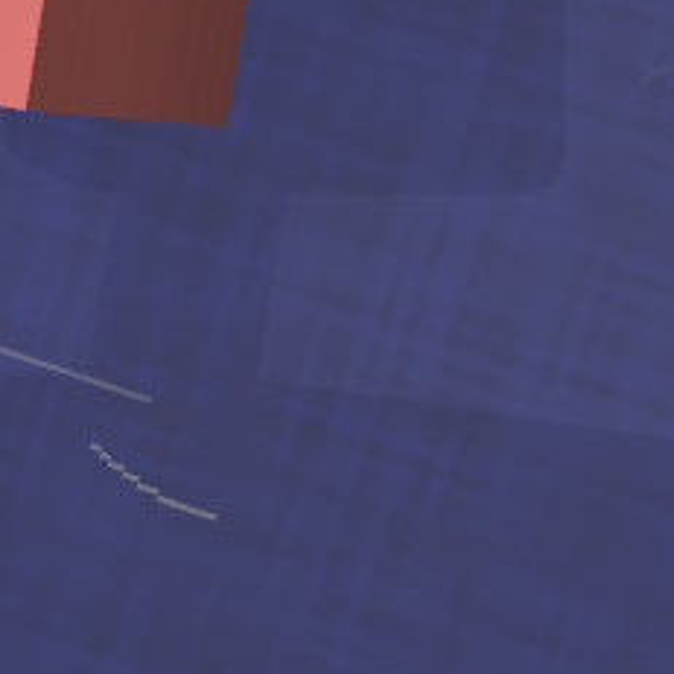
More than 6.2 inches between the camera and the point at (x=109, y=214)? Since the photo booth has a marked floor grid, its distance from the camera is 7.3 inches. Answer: yes
